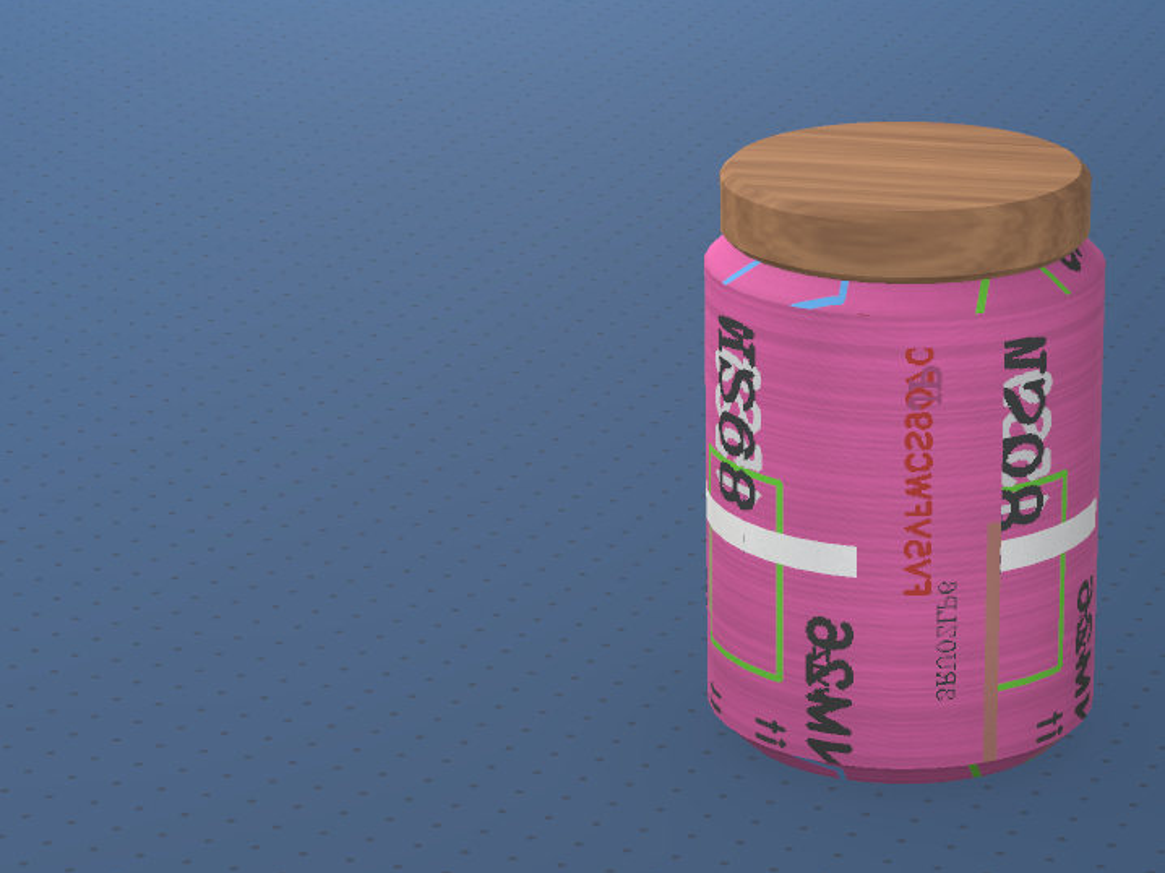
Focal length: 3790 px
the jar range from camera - 0.751 meters
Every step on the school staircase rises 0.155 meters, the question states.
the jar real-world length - 0.139 meters
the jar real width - 0.081 meters
